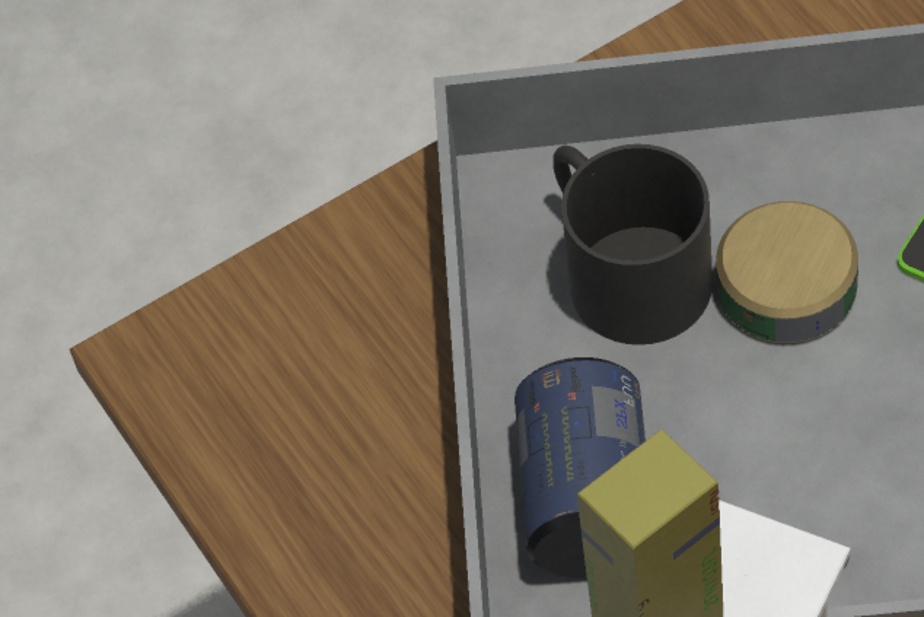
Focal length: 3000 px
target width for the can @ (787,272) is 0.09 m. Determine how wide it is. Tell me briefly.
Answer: Somewhere near 0.08 m.
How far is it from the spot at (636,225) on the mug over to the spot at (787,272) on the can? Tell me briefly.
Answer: About 0.11 m apart.
